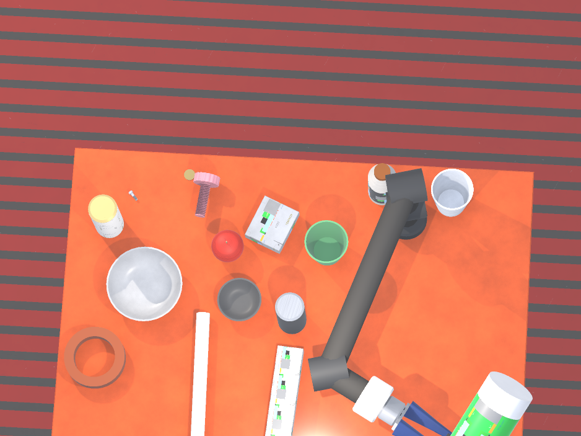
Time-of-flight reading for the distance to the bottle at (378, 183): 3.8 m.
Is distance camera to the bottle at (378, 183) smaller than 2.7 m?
no
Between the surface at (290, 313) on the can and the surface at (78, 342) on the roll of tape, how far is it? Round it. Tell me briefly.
Straight line: 0.3 m.
